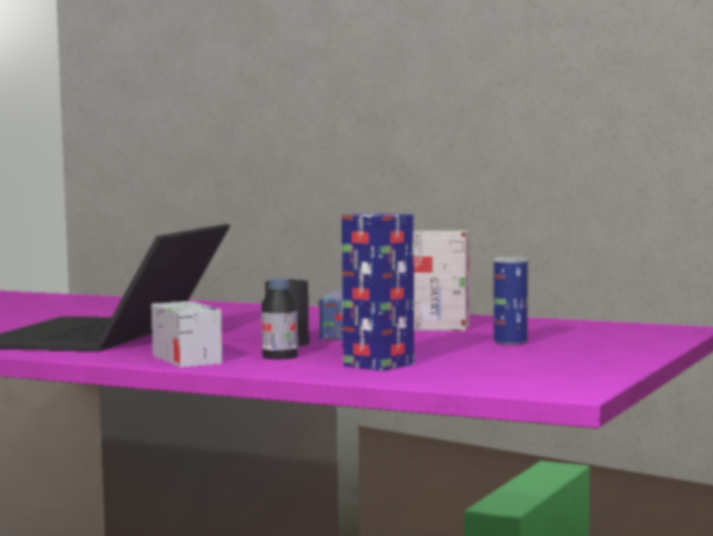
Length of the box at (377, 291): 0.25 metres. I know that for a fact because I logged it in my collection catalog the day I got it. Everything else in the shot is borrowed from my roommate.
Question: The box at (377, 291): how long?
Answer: 0.25 metres

